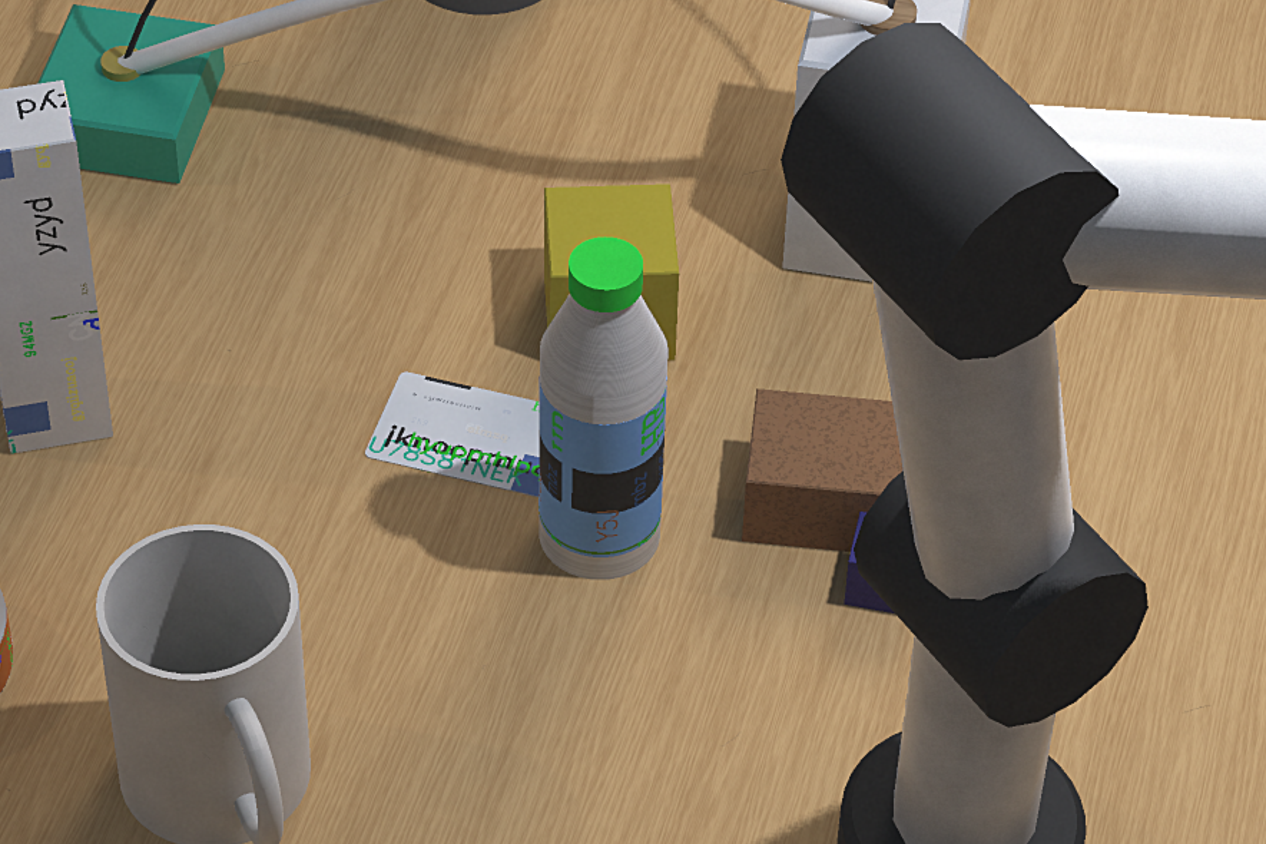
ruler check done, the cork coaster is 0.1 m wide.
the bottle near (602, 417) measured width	0.05 m
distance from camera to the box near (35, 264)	1.52 m
